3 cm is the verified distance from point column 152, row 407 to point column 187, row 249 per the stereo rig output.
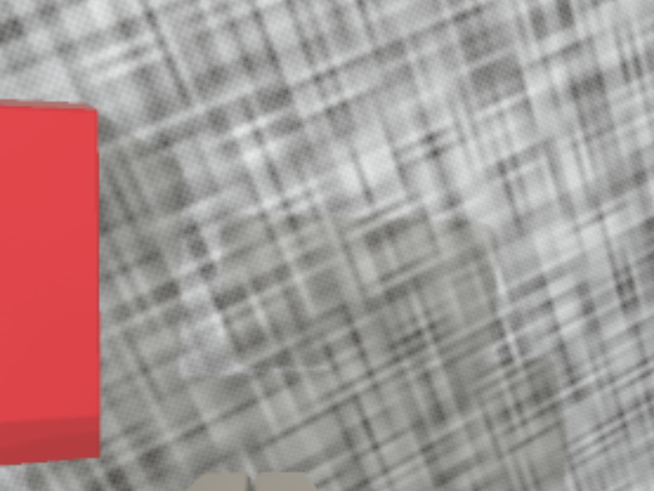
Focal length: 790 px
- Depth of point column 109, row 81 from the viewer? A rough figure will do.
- 13 cm
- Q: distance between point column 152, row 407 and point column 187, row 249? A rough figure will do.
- 3 cm
